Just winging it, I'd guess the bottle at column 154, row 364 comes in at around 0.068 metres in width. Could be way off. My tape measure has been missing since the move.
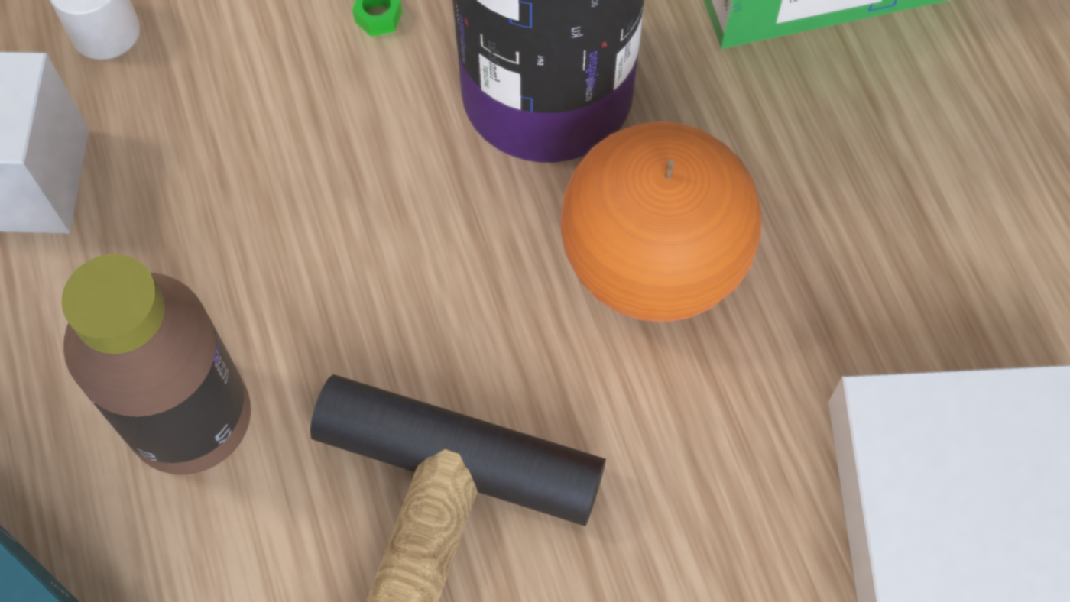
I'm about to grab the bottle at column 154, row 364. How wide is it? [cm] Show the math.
Depth ≈ 48.2 cm
Edges: (96, 407), (209, 317)
Size in the image = √((209 − 96)² + (407 − 317)²) = 144 px
Focal length ≈ 1410 px
Physical size = depth × size in the image / focal length = 48.2 × 144 / 1410 = 4.9 cm
